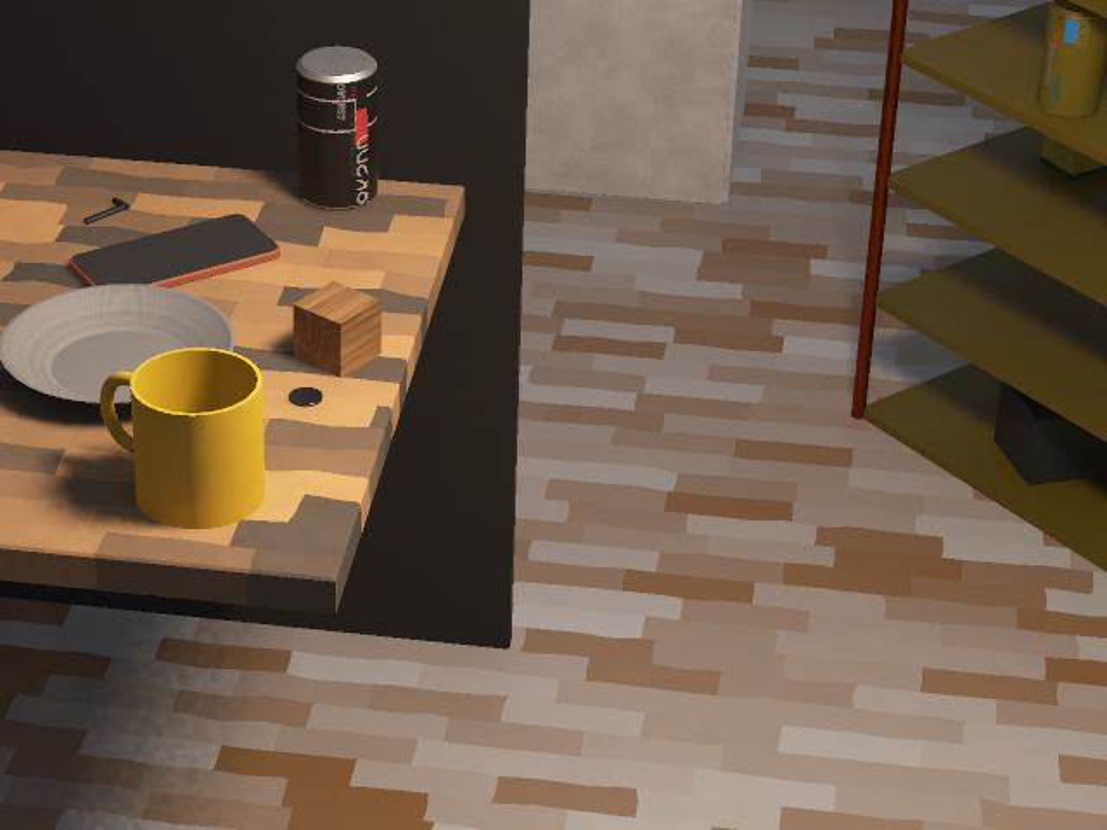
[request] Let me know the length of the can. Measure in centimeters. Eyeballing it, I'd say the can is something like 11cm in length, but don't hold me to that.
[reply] 13
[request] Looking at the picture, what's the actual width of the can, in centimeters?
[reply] 6
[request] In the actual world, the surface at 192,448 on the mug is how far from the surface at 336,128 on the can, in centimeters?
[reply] 48
